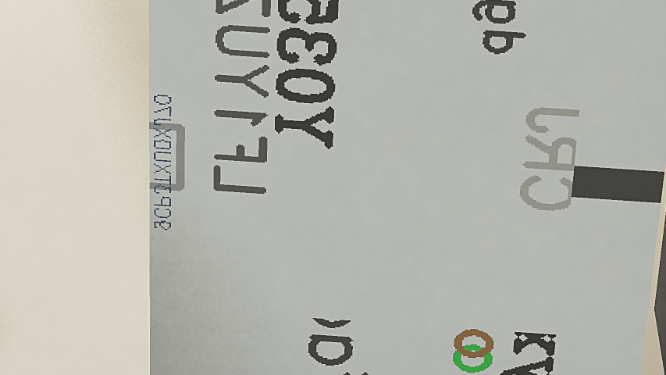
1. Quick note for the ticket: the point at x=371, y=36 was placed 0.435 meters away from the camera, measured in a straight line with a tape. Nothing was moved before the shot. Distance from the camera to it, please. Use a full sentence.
The z-distance from the camera to the point at x=371, y=36 is 0.435 meters.
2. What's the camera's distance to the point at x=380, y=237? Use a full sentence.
The z-distance from the camera to the point at x=380, y=237 is 0.456 meters.
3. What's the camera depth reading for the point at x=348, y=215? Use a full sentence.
The point at x=348, y=215 is at a depth of 0.454 meters.
